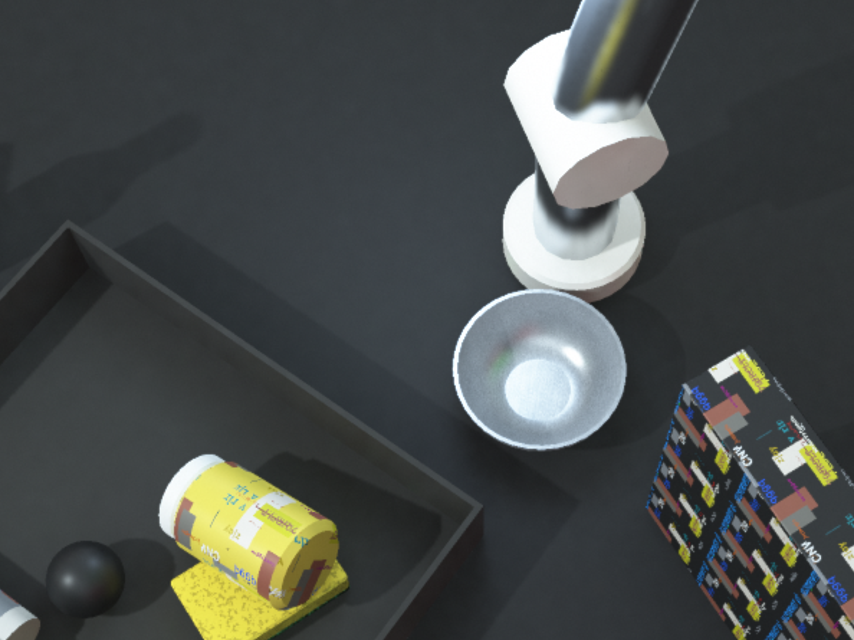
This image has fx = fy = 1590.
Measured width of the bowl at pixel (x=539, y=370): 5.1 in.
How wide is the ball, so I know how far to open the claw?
2.1 in
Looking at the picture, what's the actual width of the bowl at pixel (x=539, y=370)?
5.1 in
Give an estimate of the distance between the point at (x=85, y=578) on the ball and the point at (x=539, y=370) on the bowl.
15 in
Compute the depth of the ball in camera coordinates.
45.1 in
